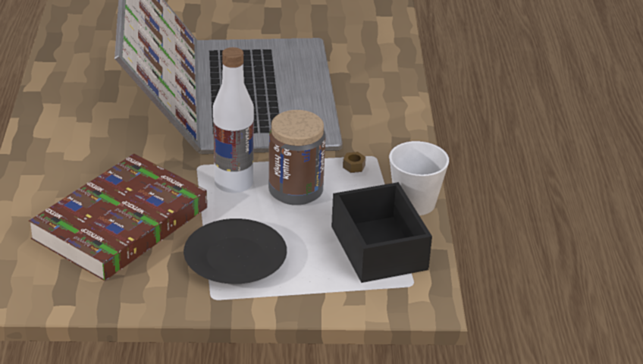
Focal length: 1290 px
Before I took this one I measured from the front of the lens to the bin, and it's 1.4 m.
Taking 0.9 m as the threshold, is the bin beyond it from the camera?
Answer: Yes
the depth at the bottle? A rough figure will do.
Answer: About 1.4 m
